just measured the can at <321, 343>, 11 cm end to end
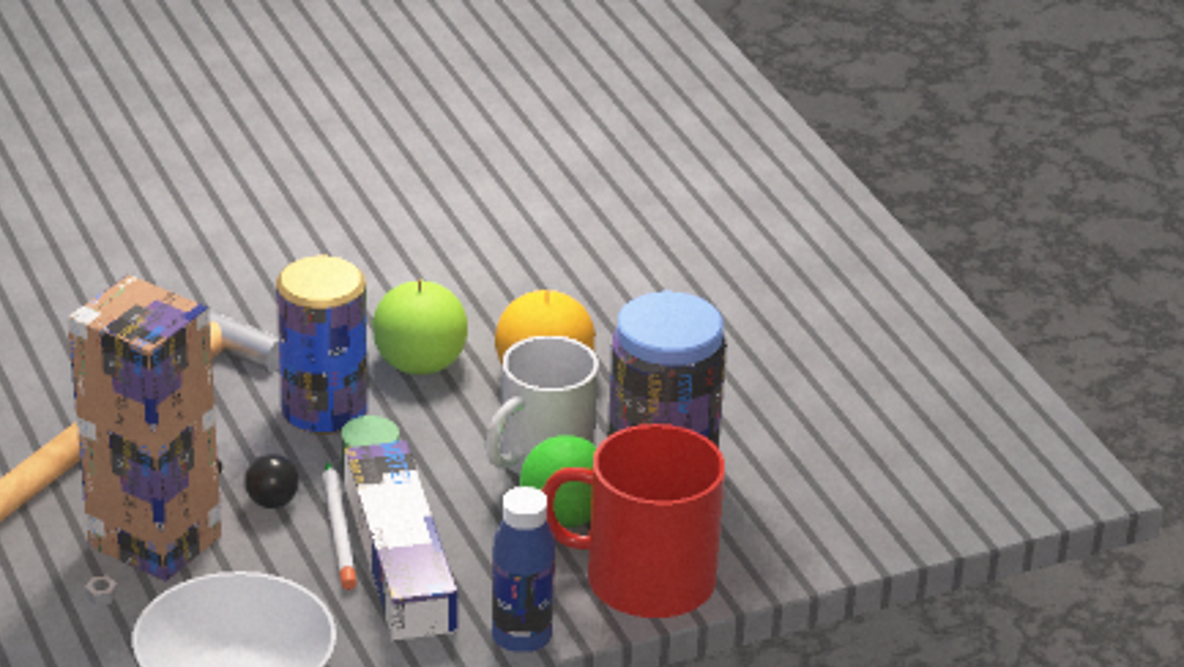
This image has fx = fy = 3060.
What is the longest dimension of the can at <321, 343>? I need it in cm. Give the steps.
Actual size = 11.0 cm (as stated)
So the length is 11.0 cm.
